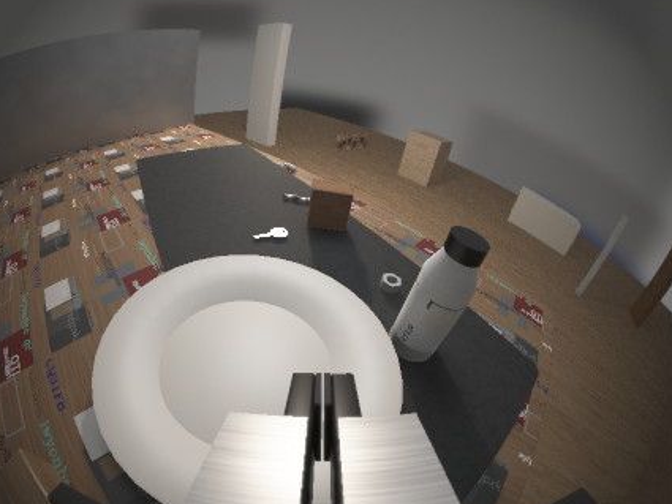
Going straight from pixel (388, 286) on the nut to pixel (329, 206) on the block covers 12.3 centimetres.
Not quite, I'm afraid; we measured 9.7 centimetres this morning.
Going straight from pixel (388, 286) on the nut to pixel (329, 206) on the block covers 9.7 centimetres.
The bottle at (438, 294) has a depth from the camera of 14 centimetres.
